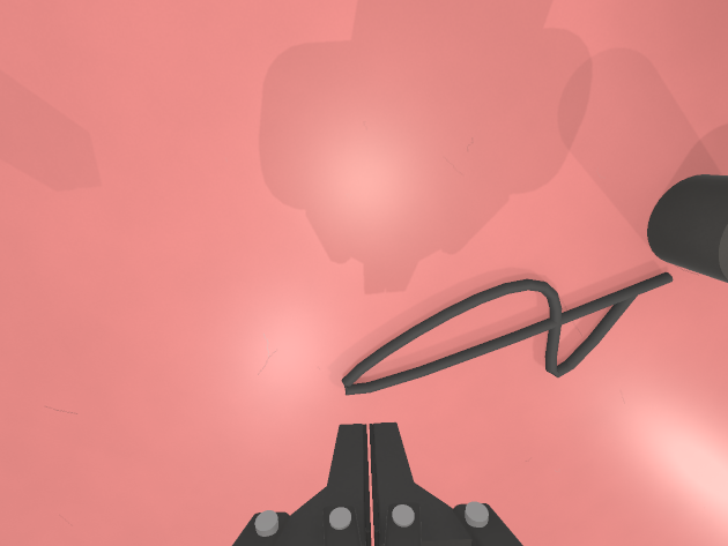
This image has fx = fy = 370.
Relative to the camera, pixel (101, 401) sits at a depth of 16 cm.
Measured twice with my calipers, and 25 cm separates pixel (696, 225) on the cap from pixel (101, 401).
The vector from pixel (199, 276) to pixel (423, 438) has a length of 13 cm.
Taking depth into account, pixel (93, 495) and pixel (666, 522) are 31 cm apart.
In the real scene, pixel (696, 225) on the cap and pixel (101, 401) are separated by 25 cm, point to point.
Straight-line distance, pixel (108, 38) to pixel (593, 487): 30 cm.
